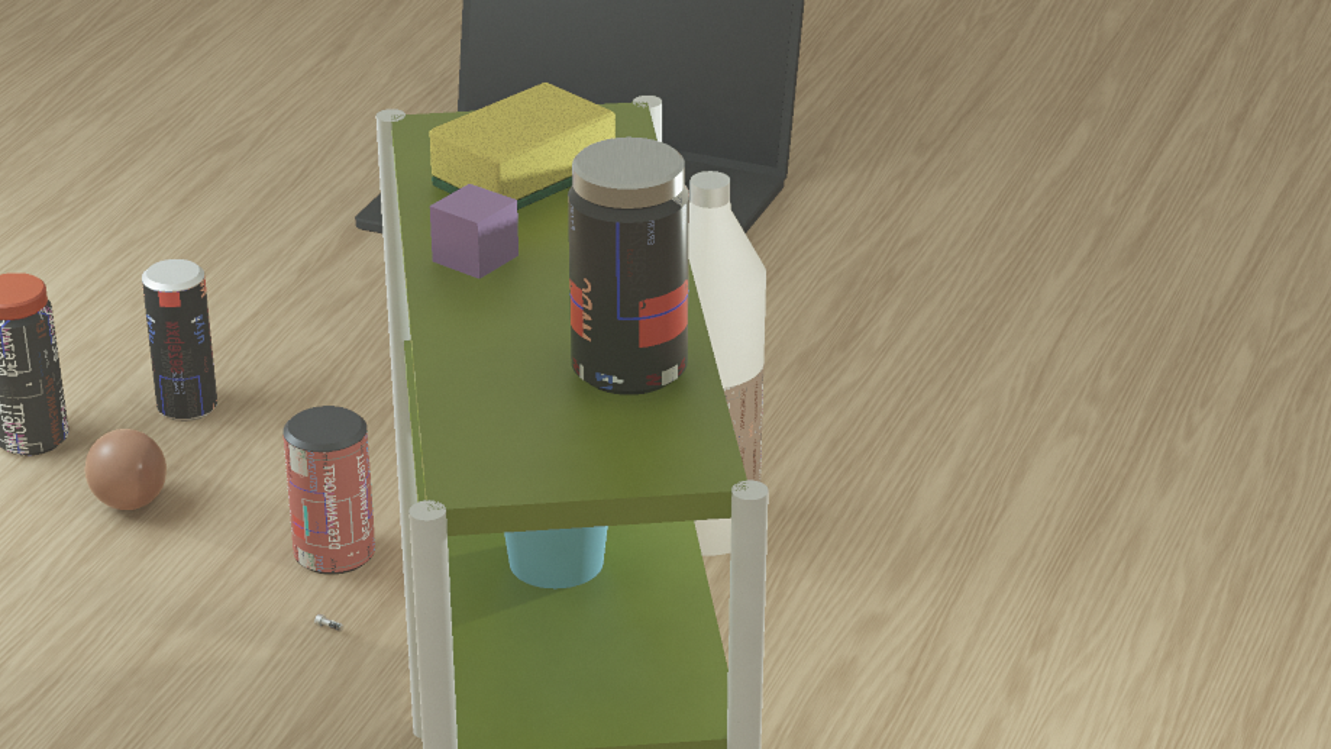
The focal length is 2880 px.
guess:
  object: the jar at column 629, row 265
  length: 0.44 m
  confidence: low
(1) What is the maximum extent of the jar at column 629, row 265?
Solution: 0.14 m
